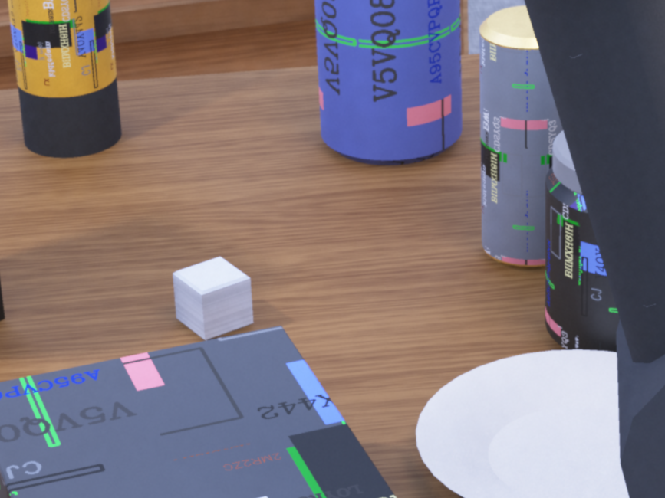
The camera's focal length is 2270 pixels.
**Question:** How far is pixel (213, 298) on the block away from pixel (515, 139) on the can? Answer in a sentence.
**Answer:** Measured point to point, pixel (213, 298) on the block and pixel (515, 139) on the can are 178 mm apart.

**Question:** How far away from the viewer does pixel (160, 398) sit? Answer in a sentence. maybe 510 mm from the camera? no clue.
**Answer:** Relative to the camera, pixel (160, 398) sits at a depth of 997 mm.

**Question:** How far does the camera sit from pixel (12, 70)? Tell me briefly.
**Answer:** Along the camera's viewing axis, pixel (12, 70) is 2755 mm out.

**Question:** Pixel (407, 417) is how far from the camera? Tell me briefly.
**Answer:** The z-distance from the camera to pixel (407, 417) is 1091 mm.

